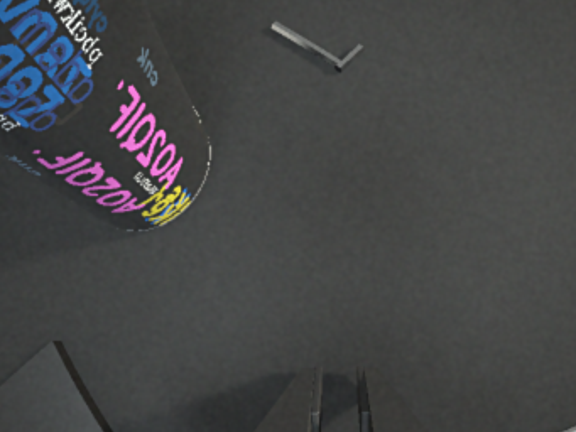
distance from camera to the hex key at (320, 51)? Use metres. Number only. 0.156
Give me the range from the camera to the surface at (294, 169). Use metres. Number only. 0.146
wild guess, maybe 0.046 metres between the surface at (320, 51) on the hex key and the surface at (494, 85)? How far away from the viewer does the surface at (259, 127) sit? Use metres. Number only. 0.152
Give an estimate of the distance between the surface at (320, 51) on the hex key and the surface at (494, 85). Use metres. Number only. 0.077
